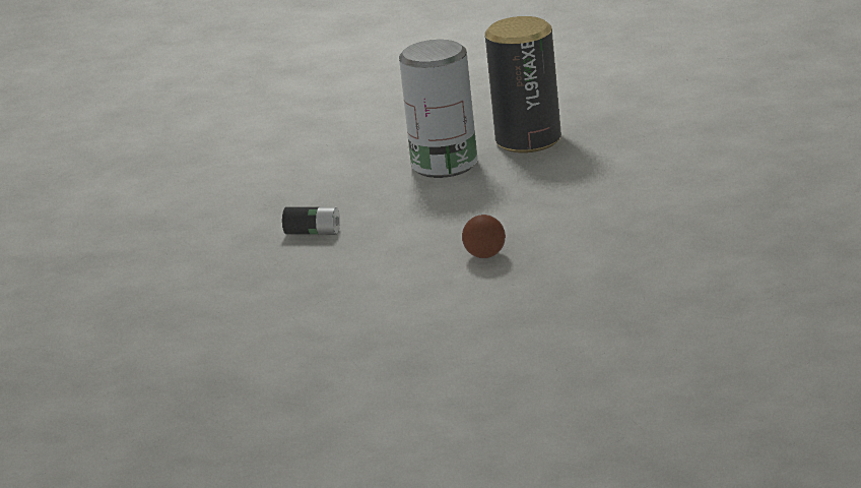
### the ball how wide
I'd estimate 0.04 m.

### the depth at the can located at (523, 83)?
Depth: 2.75 m.

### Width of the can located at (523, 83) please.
Probably around 0.06 m.

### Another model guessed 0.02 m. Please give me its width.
The can located at (523, 83): about 0.06 m.

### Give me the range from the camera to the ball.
2.55 m or so.

